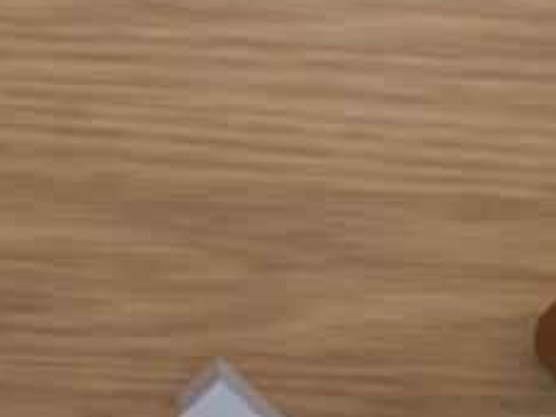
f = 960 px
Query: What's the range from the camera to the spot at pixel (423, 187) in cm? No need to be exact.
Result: 37 centimeters
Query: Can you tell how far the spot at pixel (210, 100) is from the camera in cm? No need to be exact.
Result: 36 centimeters
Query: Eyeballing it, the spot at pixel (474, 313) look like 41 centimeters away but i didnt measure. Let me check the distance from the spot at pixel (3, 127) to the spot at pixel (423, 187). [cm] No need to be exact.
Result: 16 centimeters
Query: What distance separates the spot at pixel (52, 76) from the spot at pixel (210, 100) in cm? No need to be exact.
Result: 6 centimeters
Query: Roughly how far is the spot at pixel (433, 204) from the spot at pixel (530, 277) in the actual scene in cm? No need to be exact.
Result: 5 centimeters
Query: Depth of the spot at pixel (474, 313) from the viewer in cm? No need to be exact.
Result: 39 centimeters
